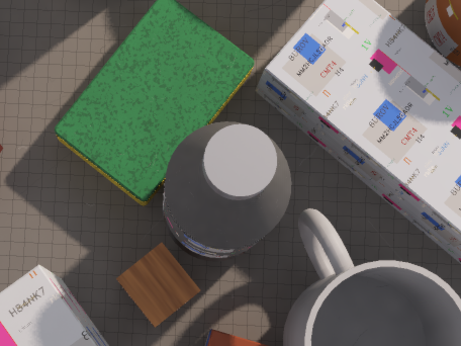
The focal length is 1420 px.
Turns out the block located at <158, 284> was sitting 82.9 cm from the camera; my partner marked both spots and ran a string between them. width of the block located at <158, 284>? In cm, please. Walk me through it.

Depth ~ 82.9 cm (from the question)
Endpoints: (135, 303), (180, 266)
Span in pixels = sqrt((180 - 135)**2 + (303 - 266)**2) = 58 px
True span = depth * span in pixels / focal length = 82.9 * 58 / 1420 = 3.4 cm
